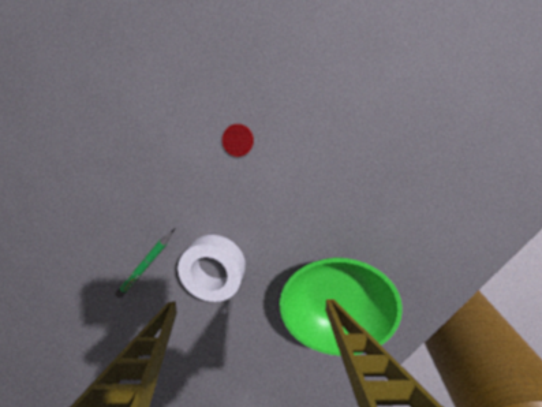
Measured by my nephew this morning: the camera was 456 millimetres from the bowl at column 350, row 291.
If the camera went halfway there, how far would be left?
228 millimetres
